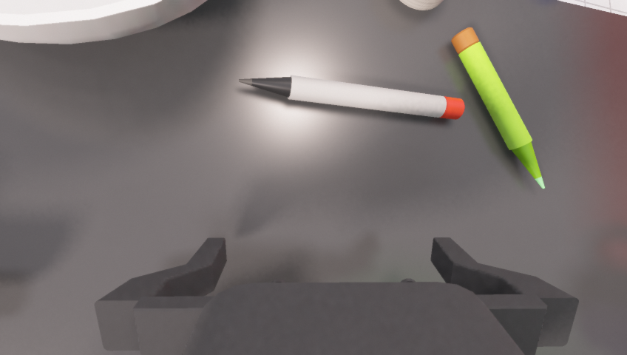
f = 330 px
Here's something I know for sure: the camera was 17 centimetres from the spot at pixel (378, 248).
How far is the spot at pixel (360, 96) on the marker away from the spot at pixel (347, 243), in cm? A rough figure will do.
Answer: The Euclidean distance from the spot at pixel (360, 96) on the marker to the spot at pixel (347, 243) measures 7 centimetres.
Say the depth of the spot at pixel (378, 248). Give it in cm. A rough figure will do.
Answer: The distance between the lens and the spot at pixel (378, 248) is 17 centimetres.
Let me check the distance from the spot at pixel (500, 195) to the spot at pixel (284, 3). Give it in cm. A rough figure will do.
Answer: Measured in 3D, the distance from the spot at pixel (500, 195) to the spot at pixel (284, 3) is 16 centimetres.
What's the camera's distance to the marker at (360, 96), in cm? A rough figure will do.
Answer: The depth of the marker at (360, 96) is 17 centimetres.
